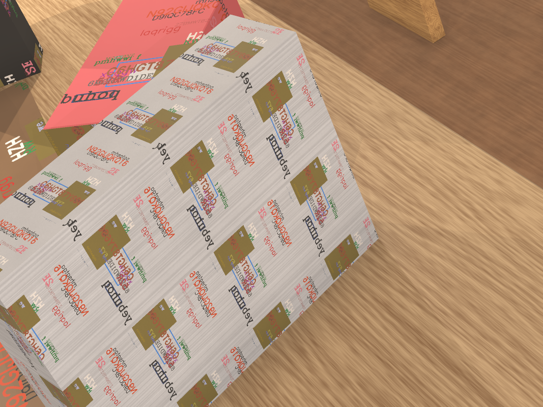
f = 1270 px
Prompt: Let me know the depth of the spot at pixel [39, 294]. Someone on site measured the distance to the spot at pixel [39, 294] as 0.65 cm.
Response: It looks closer to 0.65 m, so I'd double-check that 0.65 cm.

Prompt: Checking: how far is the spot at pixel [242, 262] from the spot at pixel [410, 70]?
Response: 1.82 m

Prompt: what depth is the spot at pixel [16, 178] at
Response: 1.023 m

